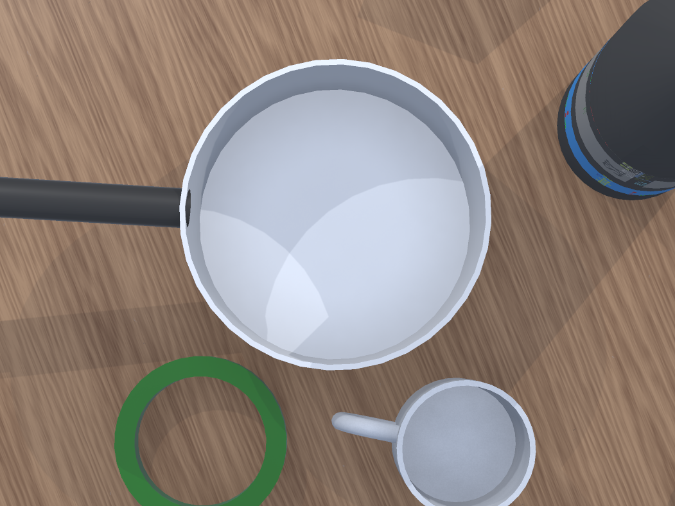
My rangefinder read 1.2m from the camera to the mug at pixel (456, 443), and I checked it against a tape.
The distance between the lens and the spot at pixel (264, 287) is 1.203m.
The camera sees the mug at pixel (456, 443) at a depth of 1.2m.
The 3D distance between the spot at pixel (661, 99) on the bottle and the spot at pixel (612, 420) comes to 0.297m.
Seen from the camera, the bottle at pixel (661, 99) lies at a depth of 0.958m.
